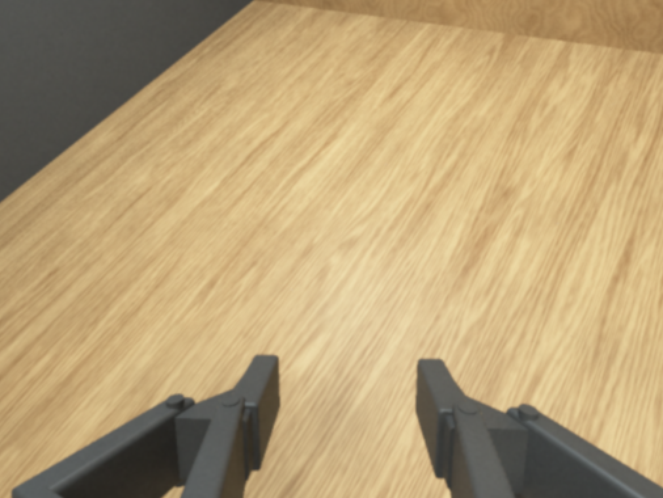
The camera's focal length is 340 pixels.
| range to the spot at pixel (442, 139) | 0.347 m |
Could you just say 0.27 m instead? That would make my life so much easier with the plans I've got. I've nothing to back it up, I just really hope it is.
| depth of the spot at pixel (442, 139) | 0.347 m |
